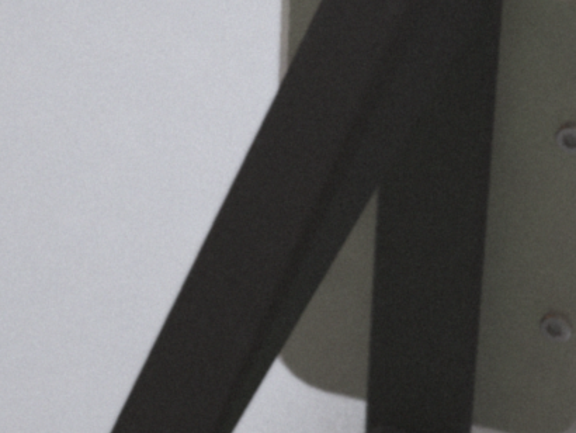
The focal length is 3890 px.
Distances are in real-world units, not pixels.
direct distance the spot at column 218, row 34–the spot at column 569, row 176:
15 inches
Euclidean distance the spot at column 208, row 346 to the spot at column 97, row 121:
18 inches
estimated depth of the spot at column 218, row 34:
38 inches
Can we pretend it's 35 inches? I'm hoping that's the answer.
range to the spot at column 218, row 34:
38 inches
